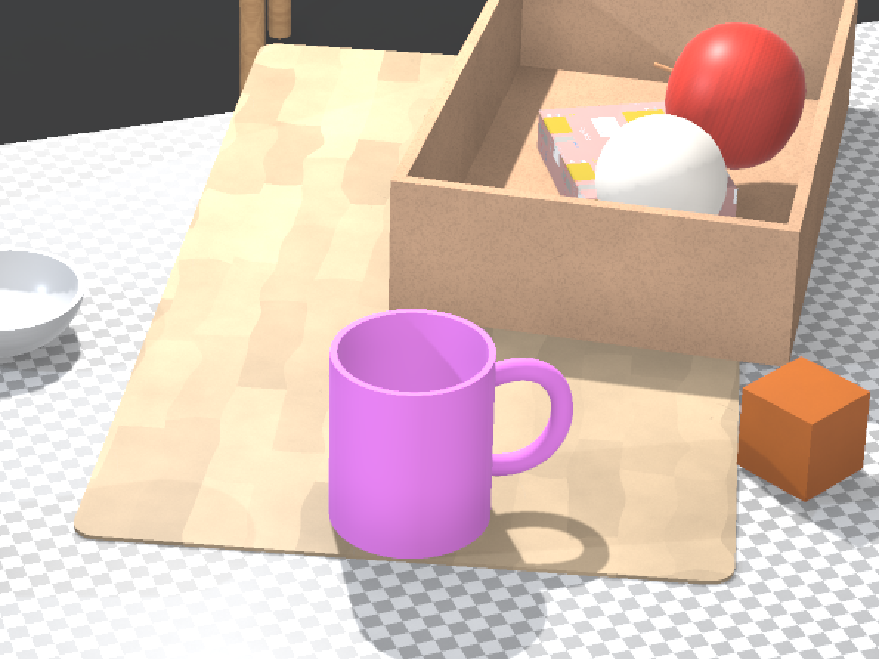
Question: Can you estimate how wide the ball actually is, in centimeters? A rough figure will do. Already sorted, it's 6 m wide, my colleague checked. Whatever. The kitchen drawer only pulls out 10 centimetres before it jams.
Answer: That 6 m doesn't fit this picture. I'd estimate 6 centimetres.

